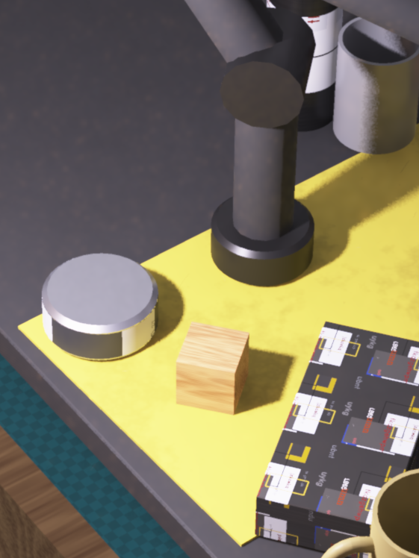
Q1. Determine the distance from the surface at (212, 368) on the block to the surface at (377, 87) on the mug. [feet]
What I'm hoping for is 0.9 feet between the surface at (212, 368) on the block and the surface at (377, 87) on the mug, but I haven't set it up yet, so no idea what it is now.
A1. 1 foot

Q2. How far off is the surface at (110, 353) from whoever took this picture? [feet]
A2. 5.6 feet

